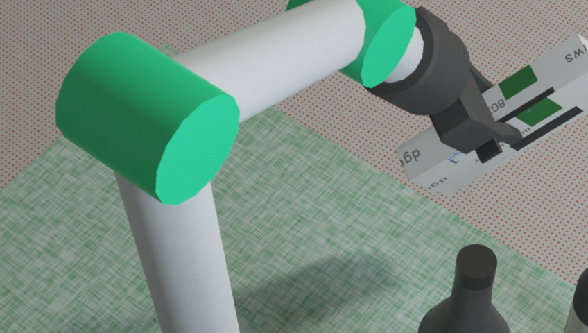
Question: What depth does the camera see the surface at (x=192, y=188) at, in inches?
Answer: 27.2 inches

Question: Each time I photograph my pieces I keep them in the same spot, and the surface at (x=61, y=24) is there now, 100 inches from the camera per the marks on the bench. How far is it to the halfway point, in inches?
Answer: 50 inches

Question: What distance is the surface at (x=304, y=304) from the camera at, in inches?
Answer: 50.5 inches

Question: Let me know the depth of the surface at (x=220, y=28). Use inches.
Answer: 99.4 inches

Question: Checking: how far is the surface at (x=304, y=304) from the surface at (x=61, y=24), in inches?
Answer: 54.9 inches

